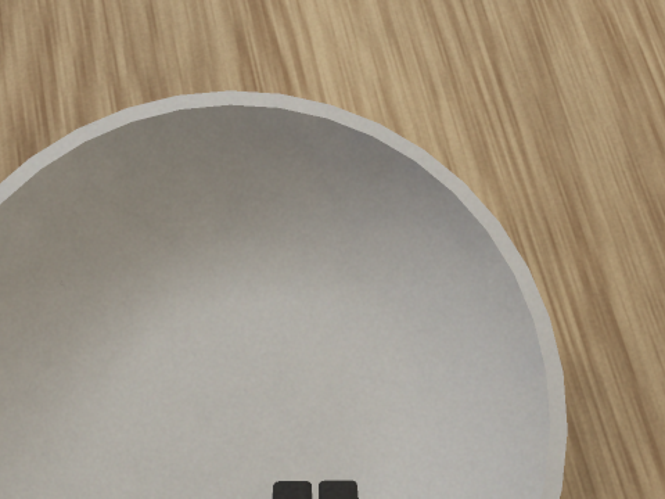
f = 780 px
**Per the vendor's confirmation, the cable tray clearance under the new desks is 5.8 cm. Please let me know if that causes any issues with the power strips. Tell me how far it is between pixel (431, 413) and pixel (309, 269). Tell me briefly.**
Approximately 3.8 cm.

